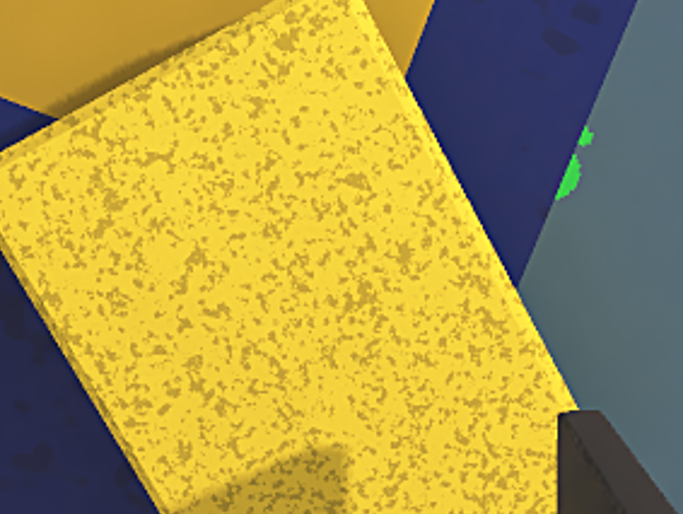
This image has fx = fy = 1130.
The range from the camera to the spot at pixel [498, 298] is 6.3 inches.
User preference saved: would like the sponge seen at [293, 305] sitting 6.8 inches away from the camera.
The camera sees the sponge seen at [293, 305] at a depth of 6.3 inches.
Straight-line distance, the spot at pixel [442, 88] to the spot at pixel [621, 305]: 1.9 inches.
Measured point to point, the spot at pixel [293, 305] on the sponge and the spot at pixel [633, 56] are 2.8 inches apart.
